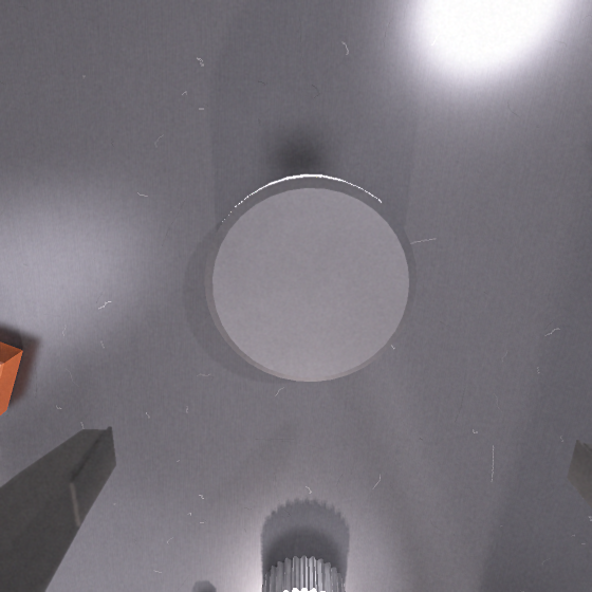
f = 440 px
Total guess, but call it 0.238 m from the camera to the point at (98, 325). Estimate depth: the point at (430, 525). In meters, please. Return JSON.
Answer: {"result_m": 0.248}
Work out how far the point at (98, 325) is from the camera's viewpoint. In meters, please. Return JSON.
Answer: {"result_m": 0.215}
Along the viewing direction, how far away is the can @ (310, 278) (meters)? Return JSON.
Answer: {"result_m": 0.171}
